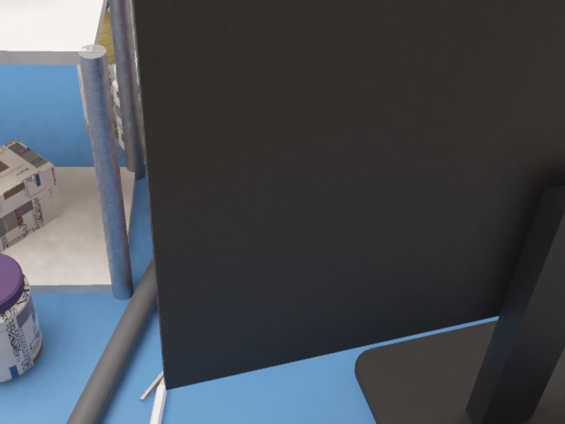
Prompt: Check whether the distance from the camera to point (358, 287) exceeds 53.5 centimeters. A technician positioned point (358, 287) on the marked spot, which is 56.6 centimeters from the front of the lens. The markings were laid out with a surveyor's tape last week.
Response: Yes

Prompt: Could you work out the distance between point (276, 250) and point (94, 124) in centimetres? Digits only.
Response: 24.4

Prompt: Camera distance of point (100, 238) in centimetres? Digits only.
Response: 87.1

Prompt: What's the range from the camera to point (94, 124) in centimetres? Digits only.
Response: 67.4

